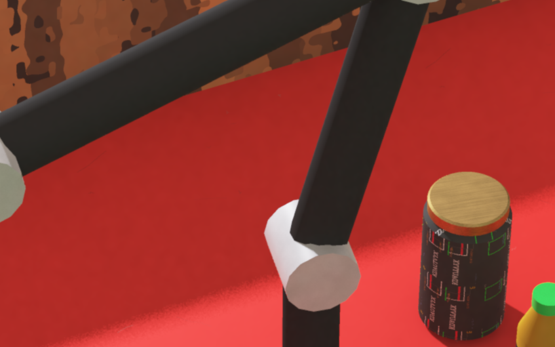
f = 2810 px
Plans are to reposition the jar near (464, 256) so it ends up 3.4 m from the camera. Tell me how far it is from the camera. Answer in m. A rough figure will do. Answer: About 2.6 m.
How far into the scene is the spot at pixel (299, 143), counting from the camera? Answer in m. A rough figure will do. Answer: About 2.9 m.
